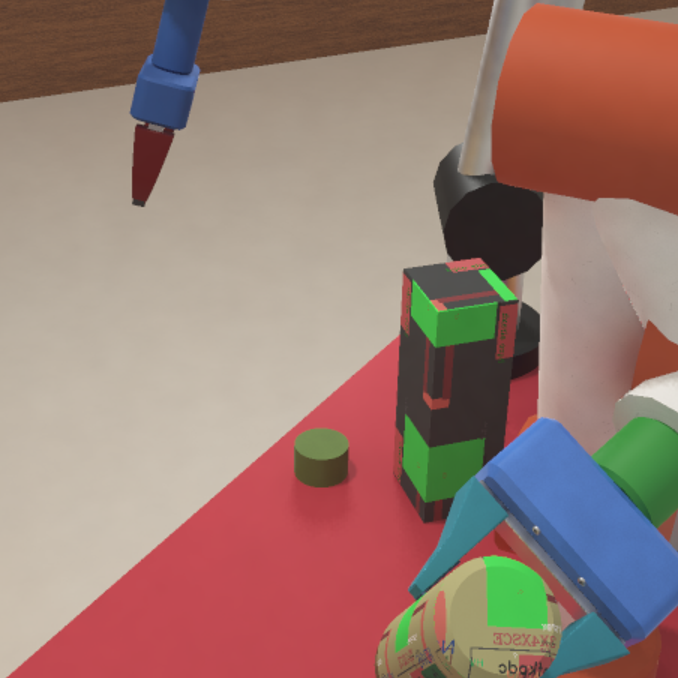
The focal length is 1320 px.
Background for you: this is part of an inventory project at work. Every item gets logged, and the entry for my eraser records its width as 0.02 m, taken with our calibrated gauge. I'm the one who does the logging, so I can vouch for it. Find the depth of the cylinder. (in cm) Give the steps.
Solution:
Real span ≈ 4.7 cm
Edges: (294, 457), (347, 457)
Span in the image = 347 - 294 = 53 px
Distance = focal length * real span / span in the image = 1320 * 4.7 / 53 = 117.1 cm
